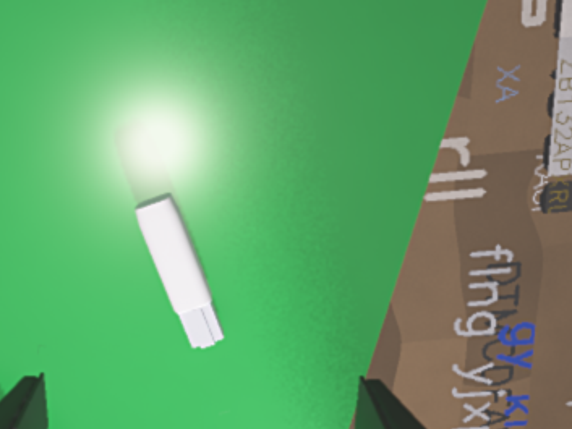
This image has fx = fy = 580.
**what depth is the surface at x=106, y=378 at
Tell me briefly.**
Along the camera's viewing axis, the surface at x=106, y=378 is 21.2 centimetres out.

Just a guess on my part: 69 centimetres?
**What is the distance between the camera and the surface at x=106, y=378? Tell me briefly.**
Relative to the camera, the surface at x=106, y=378 sits at a depth of 21.2 centimetres.

